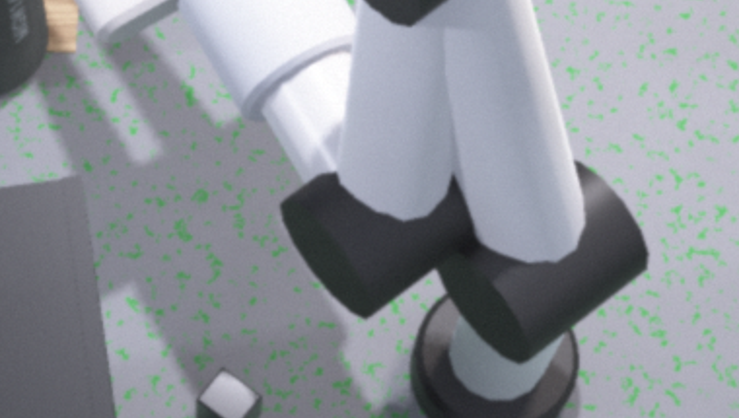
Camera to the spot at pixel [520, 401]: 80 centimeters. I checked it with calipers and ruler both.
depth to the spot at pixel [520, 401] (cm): 80
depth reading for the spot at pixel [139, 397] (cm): 82
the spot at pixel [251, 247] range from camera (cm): 84
